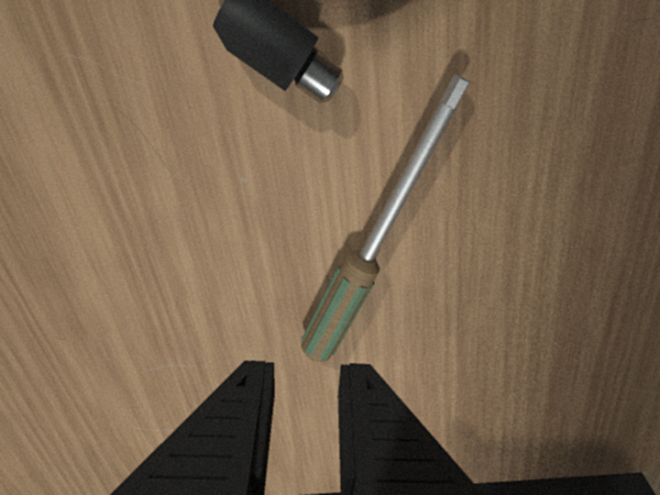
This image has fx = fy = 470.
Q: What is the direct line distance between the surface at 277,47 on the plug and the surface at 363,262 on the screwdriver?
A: Approximately 8.9 centimeters
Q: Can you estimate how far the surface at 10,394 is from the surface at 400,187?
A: Approximately 23.6 centimeters
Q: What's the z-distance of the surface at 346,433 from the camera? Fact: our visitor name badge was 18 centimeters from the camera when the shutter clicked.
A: Approximately 9 centimeters
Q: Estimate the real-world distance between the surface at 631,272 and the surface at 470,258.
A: Approximately 7.4 centimeters
